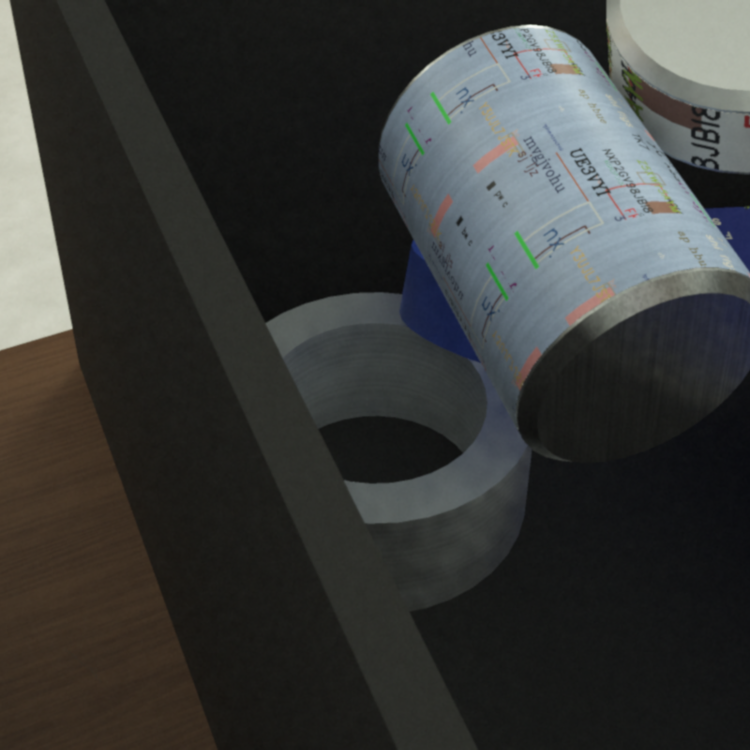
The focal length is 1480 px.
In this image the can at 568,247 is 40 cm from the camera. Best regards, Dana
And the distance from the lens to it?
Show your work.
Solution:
Distance = 40.0 cm (your figure)
Answer: 40.0 cm
